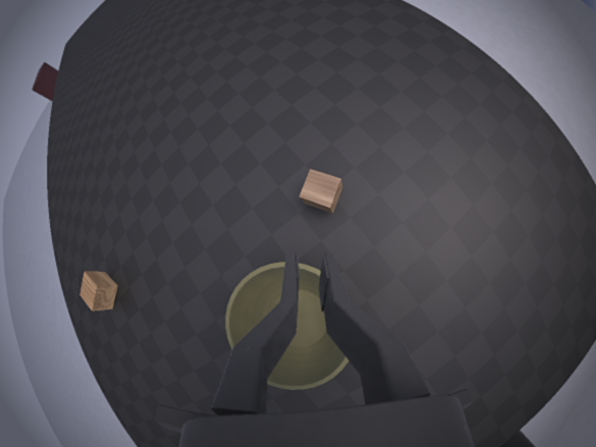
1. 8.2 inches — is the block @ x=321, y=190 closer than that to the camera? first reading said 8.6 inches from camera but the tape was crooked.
Yes
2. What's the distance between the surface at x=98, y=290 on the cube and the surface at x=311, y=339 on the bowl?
It's about 9.2 inches.
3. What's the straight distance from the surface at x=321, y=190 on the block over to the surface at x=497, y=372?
8.6 inches
